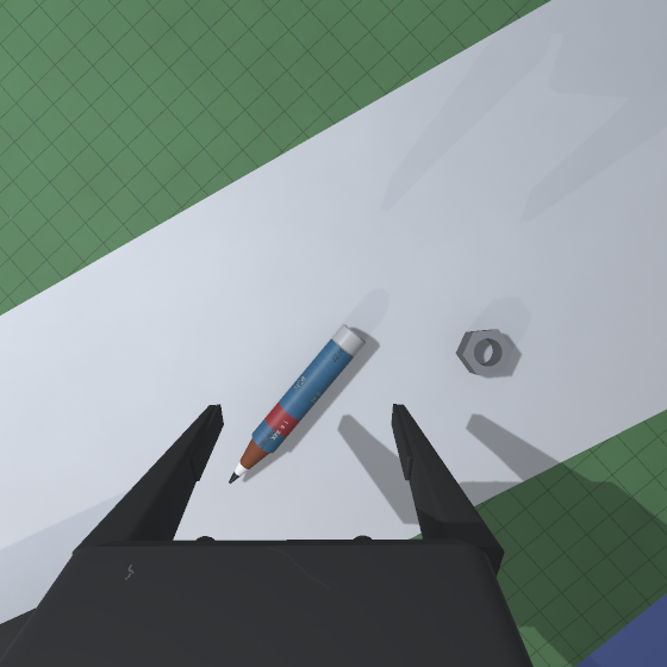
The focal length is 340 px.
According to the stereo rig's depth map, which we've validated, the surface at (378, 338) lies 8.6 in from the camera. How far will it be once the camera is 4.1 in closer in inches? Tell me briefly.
That comes to 4.5 in.
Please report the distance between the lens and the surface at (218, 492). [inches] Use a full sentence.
The distance from the camera to the surface at (218, 492) is 8.8 in.
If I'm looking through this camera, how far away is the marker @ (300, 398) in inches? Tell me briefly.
The marker @ (300, 398) sits 8 in from the camera.
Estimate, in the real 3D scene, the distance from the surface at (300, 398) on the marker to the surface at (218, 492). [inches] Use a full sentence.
The surface at (300, 398) on the marker and the surface at (218, 492) are 3.5 in apart.
